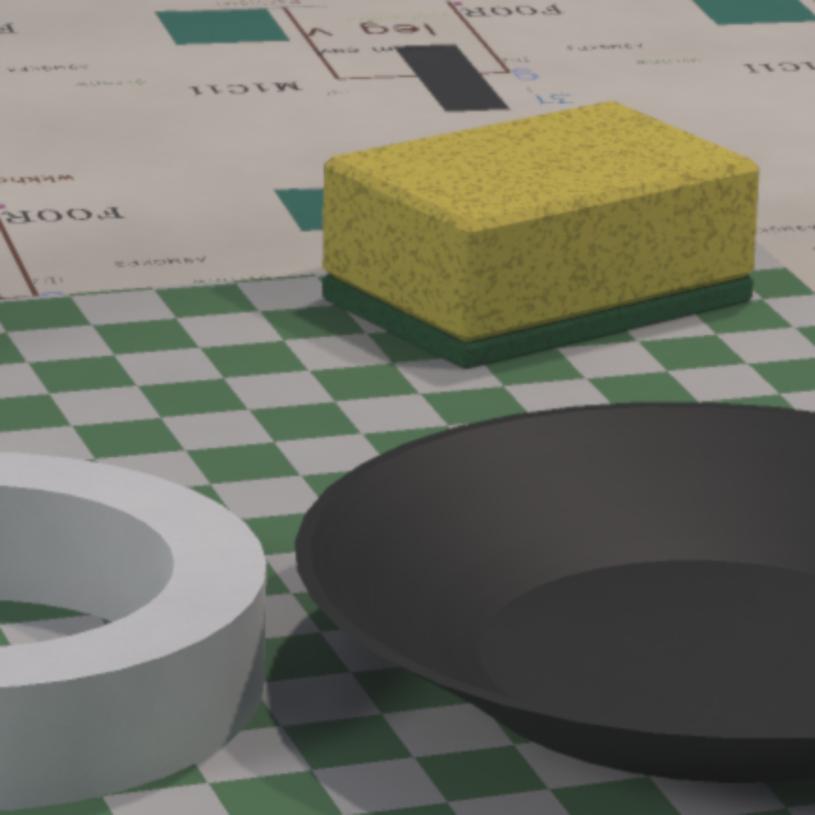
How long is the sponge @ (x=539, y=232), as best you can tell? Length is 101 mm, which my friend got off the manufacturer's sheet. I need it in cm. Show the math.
True span ≈ 10.1 cm (your figure)
No estimate is needed, so the answer is 10.1 cm.
